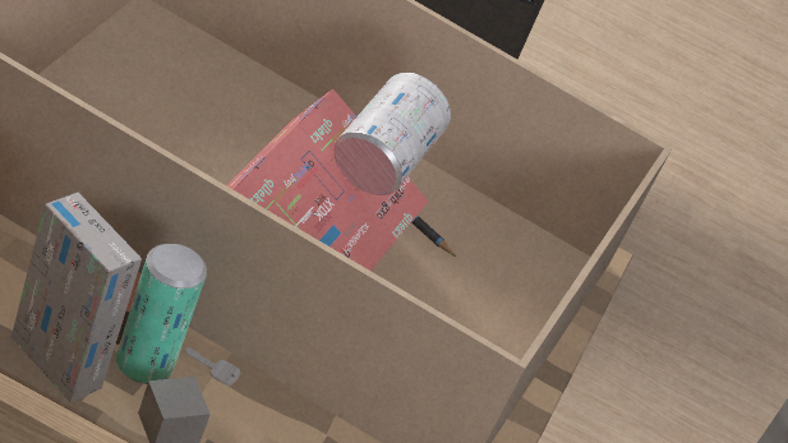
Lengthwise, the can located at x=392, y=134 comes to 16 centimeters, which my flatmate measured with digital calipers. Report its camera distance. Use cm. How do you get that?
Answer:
True size = 16.0 cm (from the question)
Edge pixels: (351, 183), (435, 85)
Size in the image = √((435 - 351)² + (183 - 85)²) = 129 px
Focal length ≈ 1910 px
Depth = focal length · true size / size in the image = 1910 · 16.0 / 129 = 236.9 cm
